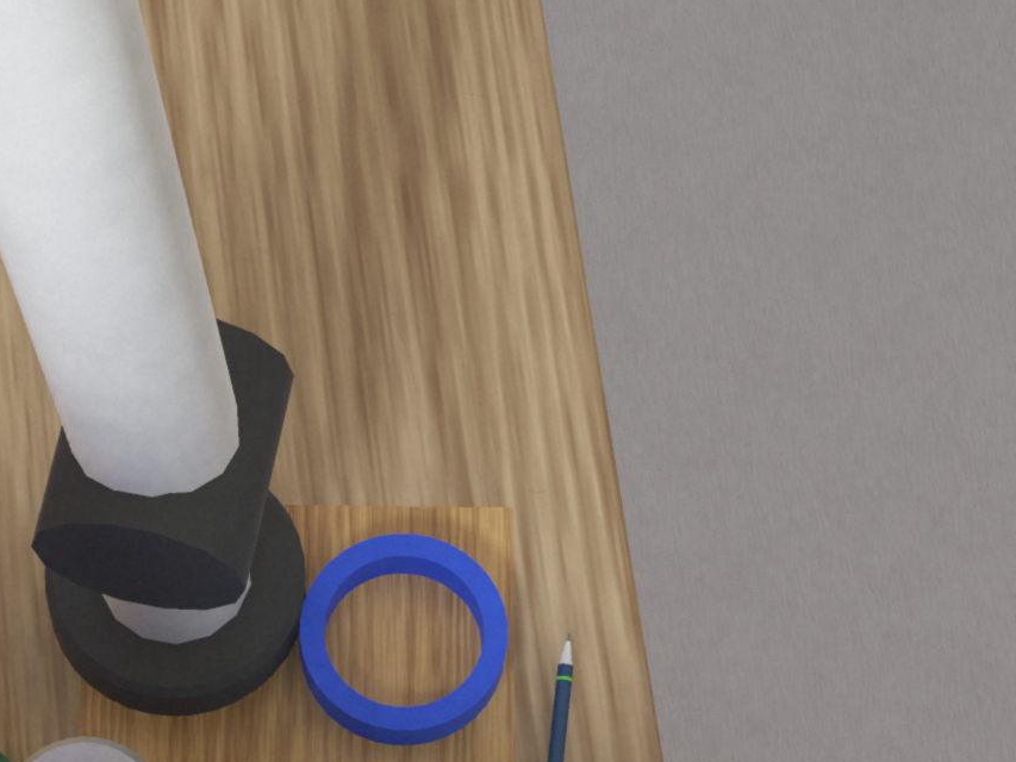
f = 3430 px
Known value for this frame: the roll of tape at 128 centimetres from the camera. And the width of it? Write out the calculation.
Distance = 128.0 cm, as given
Endpoints: (300, 639), (506, 639)
Span in the image = 506 - 300 = 206 px
Real span = distance * span in the image / focal length = 128.0 * 206 / 3430 = 7.7 cm
